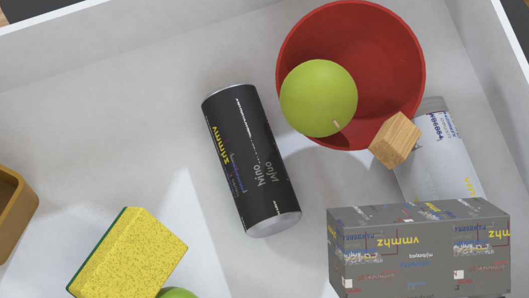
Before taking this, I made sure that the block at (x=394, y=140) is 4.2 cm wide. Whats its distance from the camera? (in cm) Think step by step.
Physical size ≈ 4.2 cm, as given
Edges: (378, 158), (412, 122)
Size in the image = √((412 − 378)² + (158 − 122)²) = 50 px
Focal length ≈ 1090 px
Depth = focal length × physical size ÷ size in the image = 1090 × 4.2 ÷ 50 = 91.6 cm
